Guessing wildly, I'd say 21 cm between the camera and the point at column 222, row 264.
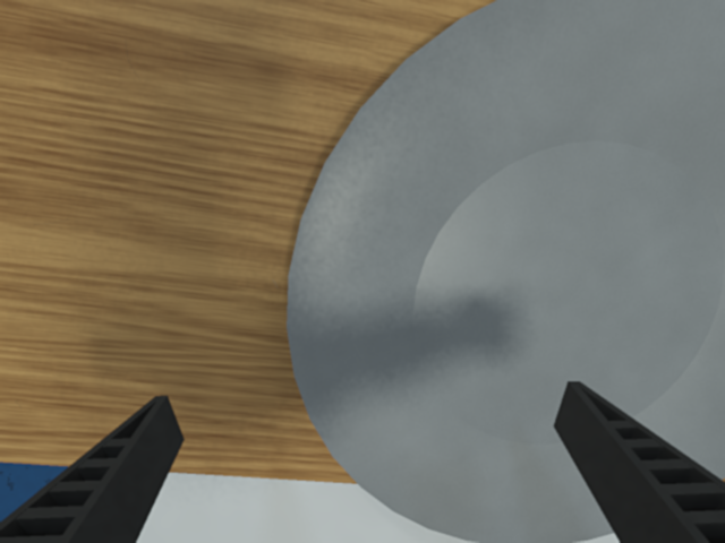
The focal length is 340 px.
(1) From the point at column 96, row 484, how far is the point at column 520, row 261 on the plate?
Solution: About 15.2 cm.
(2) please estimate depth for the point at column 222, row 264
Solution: About 14.3 cm.
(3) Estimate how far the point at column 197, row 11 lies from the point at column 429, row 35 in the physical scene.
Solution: About 8.3 cm.
